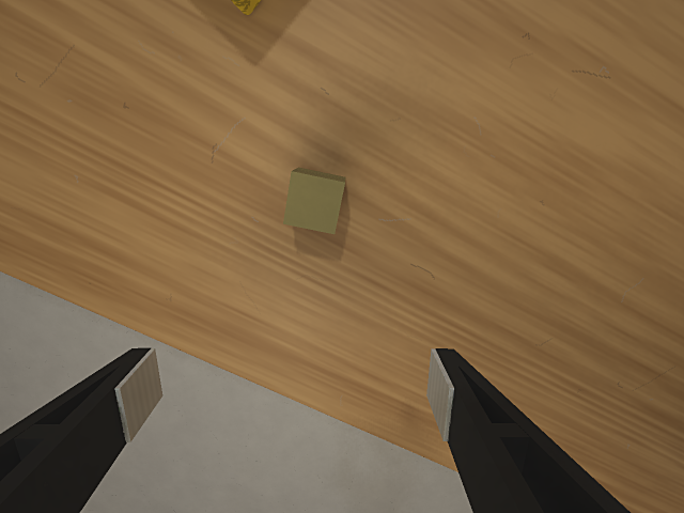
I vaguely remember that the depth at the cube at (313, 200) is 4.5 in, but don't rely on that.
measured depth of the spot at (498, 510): 2.1 in
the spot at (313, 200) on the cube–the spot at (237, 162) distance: 2.1 in
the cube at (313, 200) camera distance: 6.9 in
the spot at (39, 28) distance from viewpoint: 7 in
